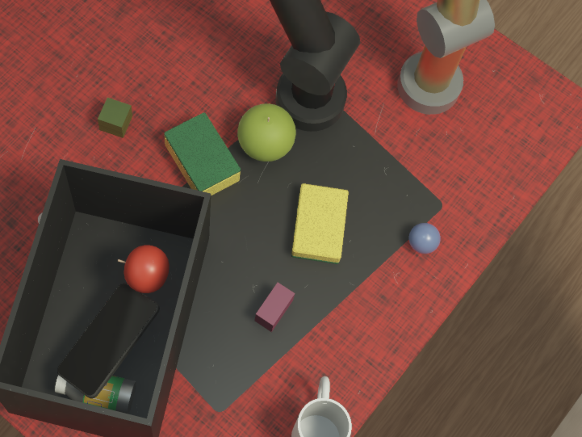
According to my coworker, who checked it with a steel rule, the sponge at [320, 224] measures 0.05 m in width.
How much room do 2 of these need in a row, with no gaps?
0.1 m
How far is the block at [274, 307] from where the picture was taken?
1.11 m
